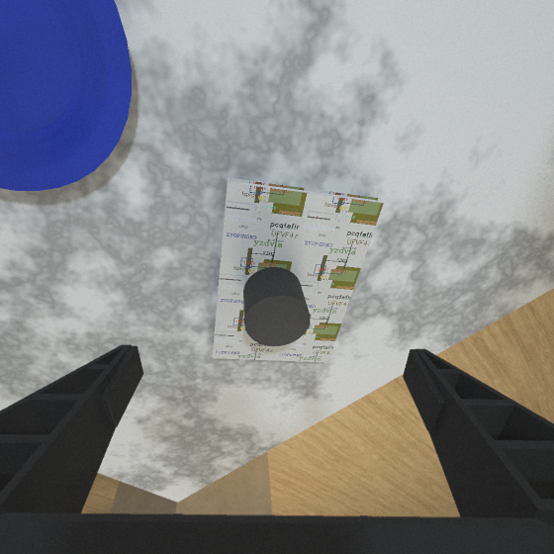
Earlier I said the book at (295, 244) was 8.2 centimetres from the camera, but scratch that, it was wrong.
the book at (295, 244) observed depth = 27.8 centimetres
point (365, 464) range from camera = 209.9 centimetres
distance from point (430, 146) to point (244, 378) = 30 centimetres
